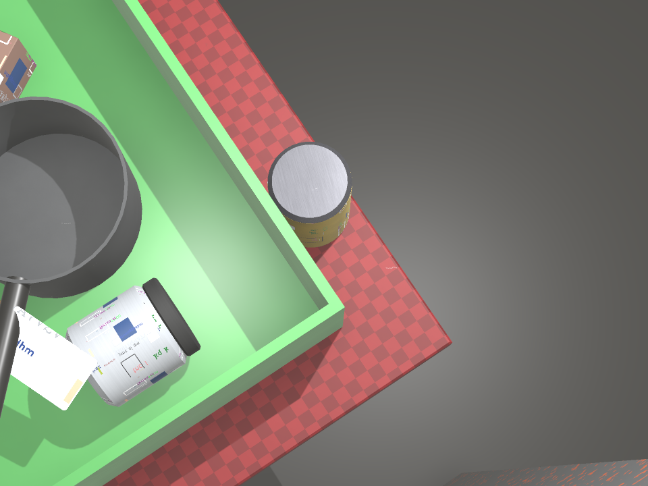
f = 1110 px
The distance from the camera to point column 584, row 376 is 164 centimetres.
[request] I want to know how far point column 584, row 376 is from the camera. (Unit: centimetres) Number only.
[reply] 164
